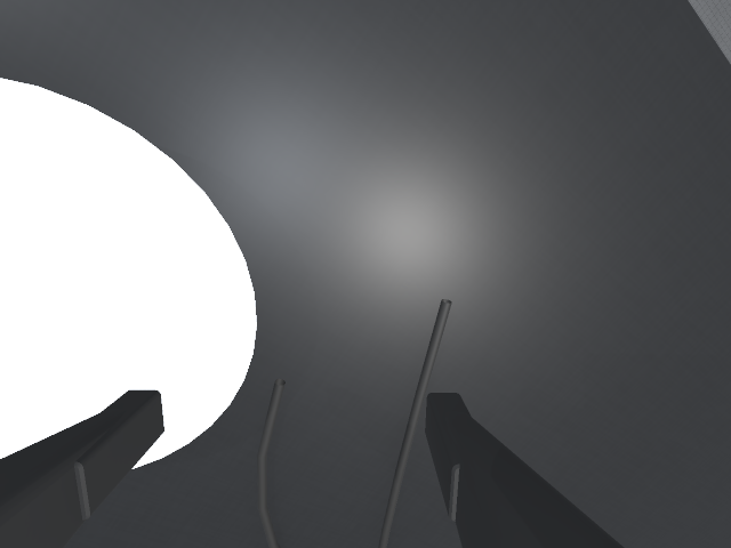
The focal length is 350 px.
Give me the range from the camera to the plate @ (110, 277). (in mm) 137 mm.
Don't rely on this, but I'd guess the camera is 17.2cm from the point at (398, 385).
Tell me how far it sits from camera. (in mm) 180 mm.
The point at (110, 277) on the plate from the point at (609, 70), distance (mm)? 214 mm.
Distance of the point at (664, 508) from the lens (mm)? 252 mm.
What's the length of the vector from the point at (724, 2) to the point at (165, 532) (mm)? 1372 mm.
